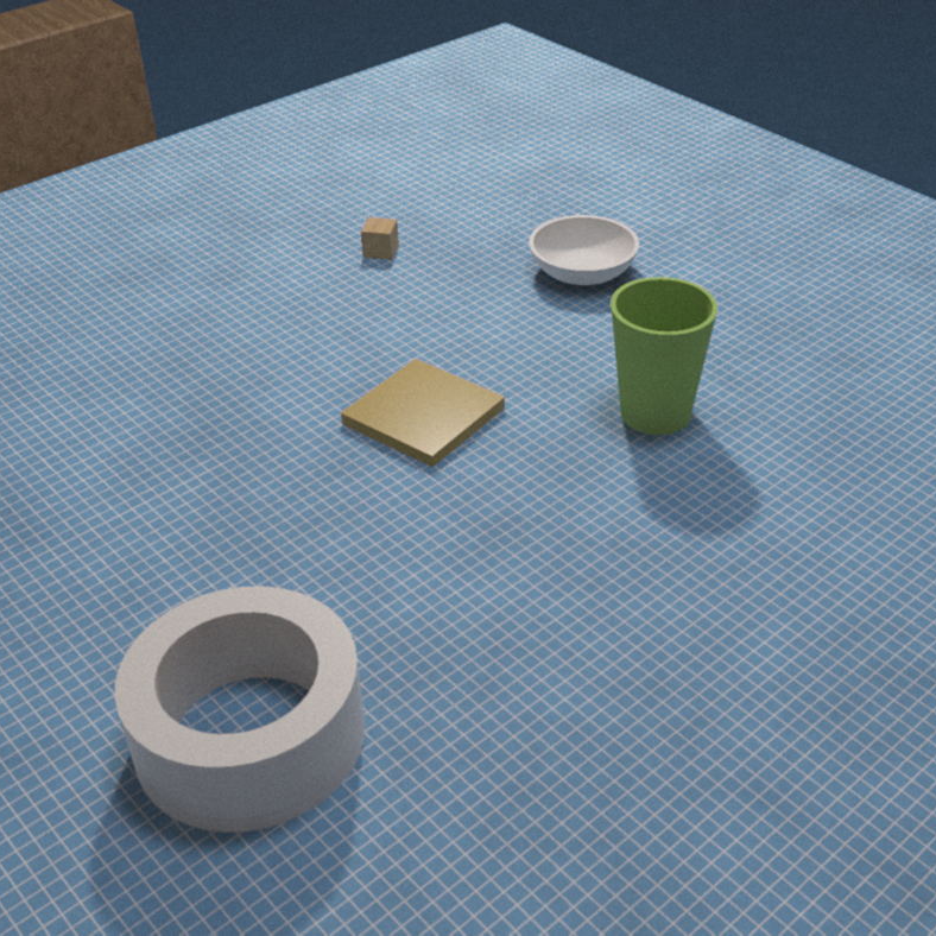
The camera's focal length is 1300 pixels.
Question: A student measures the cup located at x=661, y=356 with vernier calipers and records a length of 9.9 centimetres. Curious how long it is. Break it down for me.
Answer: Physical size ≈ 9.9 cm (given)
So the length is 9.9 cm.
